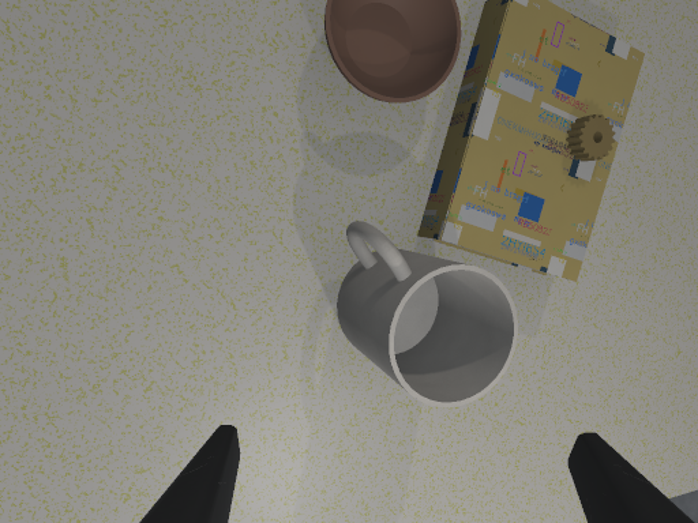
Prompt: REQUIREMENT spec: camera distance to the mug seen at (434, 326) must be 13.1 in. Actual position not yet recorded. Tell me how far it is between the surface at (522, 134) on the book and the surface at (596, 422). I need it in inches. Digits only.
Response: 10.8

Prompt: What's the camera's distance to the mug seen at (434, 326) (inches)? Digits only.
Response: 14.9

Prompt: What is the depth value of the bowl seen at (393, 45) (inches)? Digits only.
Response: 13.6

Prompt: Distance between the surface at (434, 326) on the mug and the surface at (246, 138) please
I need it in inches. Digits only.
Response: 7.6

